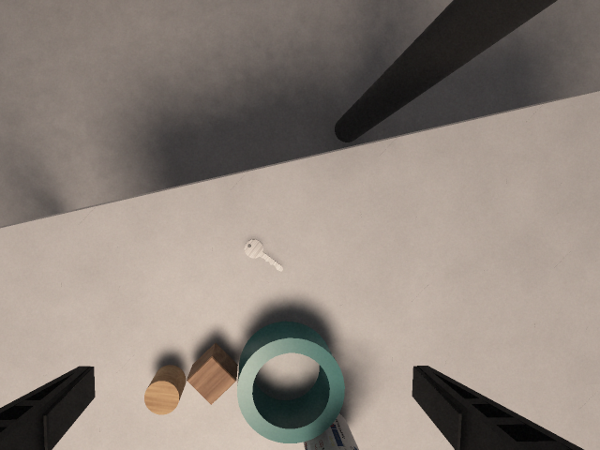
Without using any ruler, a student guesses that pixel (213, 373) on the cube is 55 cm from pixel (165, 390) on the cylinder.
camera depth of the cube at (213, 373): 31.5 cm.
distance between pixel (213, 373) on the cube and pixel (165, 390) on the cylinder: 5.2 cm.
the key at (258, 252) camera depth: 35 cm.
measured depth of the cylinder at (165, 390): 31 cm.
